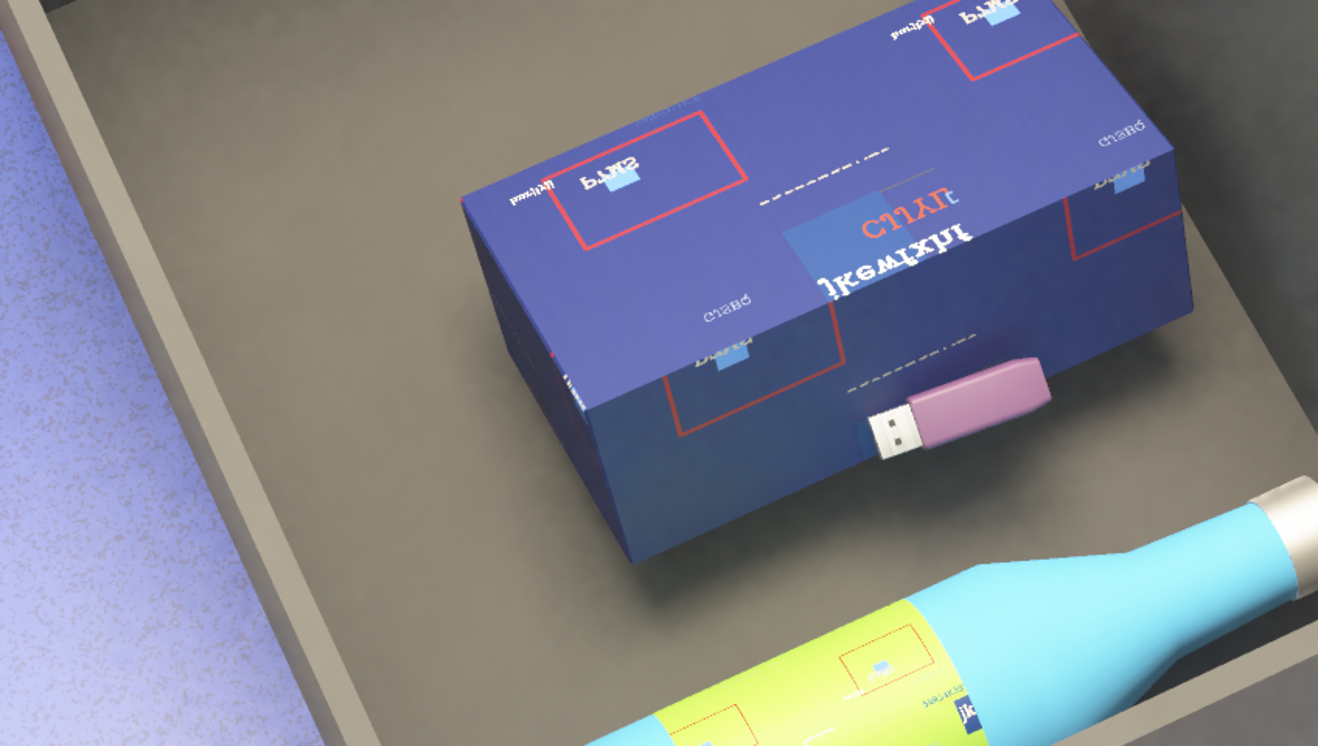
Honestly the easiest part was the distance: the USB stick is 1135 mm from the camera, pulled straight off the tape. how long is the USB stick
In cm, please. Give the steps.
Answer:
Distance from the camera: about 113.5 cm (from the question)
Endpoints: (874, 439), (1043, 378)
Span in pixels = sqrt((1043 - 874)^2 + (439 - 378)^2) = 180 px
Focal length: about 3660 px
Actual span = distance from the camera * span in pixels / focal length = 113.5 * 180 / 3660 = 5.6 cm
